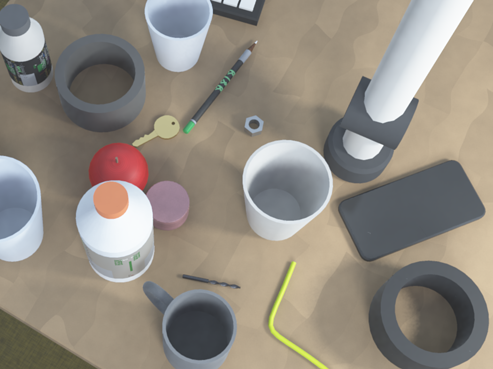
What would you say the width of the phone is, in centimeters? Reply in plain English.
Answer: Around 7.1 cm across.
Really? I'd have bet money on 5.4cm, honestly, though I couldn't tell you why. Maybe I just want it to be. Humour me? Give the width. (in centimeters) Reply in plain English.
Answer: Maybe 7.1 cm.
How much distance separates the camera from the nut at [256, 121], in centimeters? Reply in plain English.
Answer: Maybe 86.3 cm.
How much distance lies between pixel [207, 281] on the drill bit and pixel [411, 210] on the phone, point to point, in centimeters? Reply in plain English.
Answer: 22.9 cm
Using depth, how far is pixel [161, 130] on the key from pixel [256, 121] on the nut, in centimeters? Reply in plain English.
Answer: That's roughly 10.5 cm.
